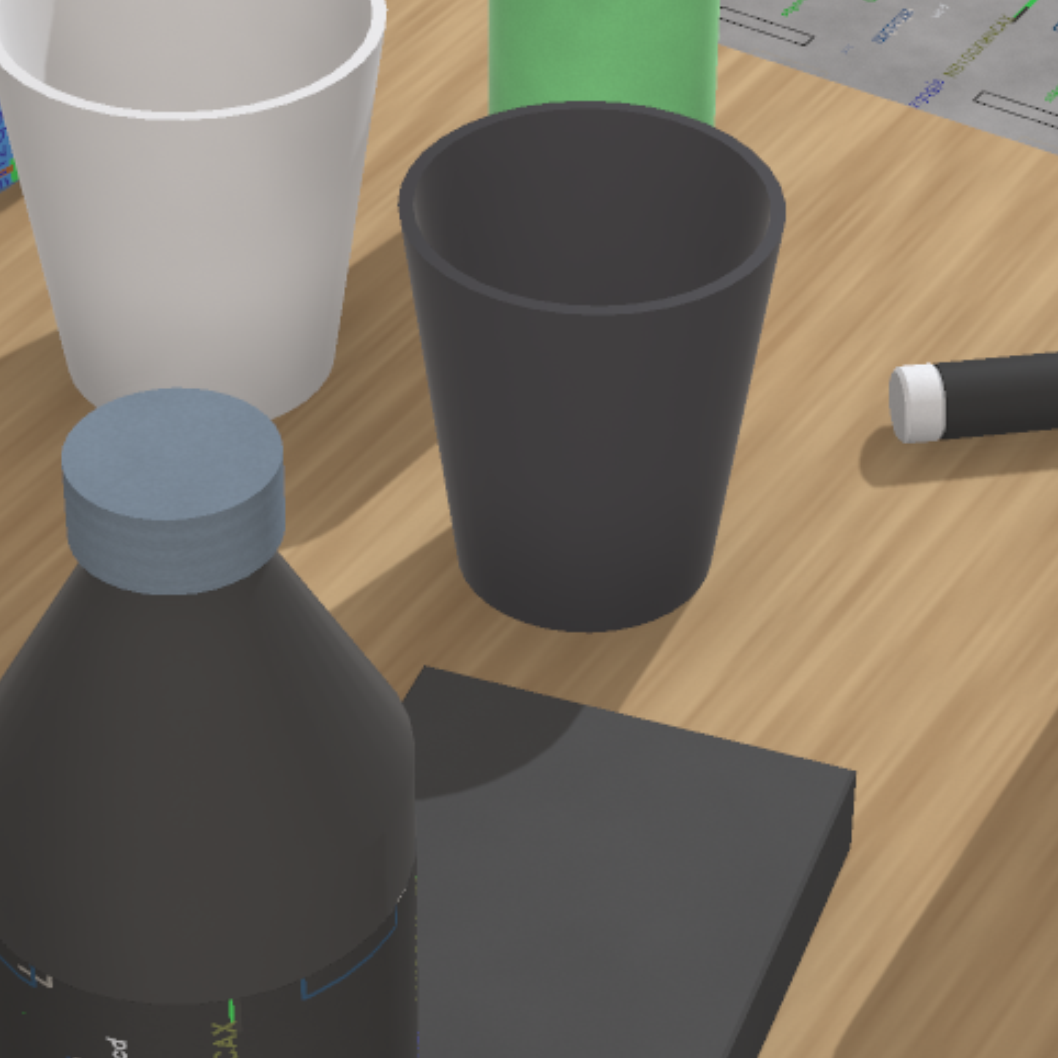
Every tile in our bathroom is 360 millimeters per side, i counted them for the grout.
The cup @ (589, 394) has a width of 65 millimeters.
